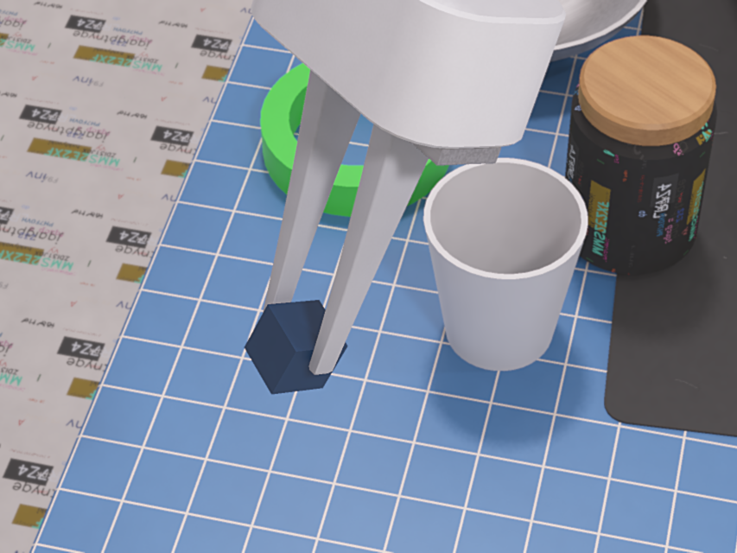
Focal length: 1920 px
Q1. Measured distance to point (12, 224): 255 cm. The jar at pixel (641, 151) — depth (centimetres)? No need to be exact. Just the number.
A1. 112

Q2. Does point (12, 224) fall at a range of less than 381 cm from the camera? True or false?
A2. true

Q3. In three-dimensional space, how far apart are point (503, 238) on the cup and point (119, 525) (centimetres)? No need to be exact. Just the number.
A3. 29

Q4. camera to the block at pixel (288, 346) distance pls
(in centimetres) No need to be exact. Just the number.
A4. 73

